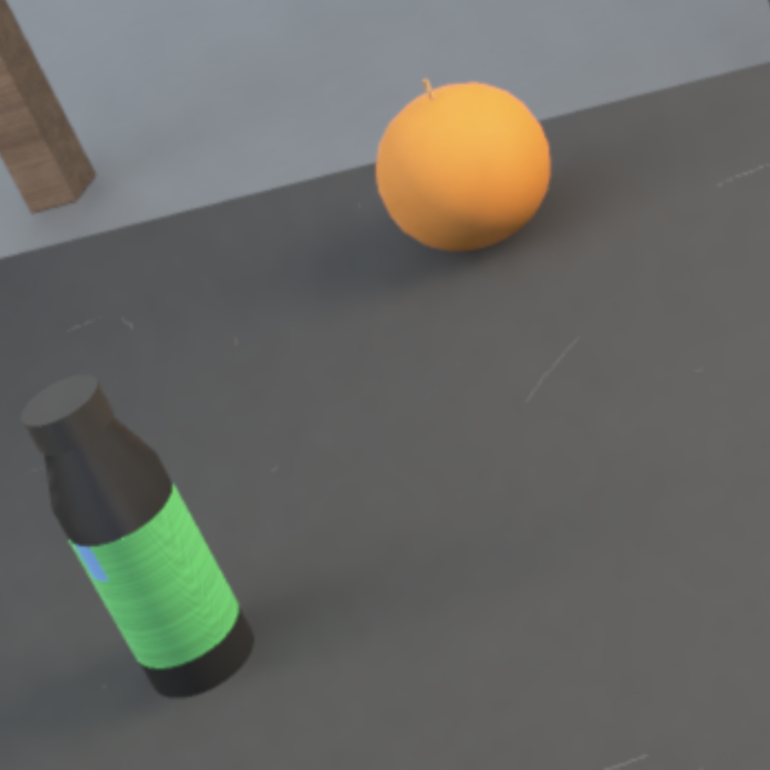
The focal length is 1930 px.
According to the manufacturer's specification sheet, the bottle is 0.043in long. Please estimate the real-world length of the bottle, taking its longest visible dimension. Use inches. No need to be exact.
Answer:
About 5in, going by the photo. Is 0.043in a typo?
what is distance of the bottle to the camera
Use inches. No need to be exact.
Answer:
27in or so.
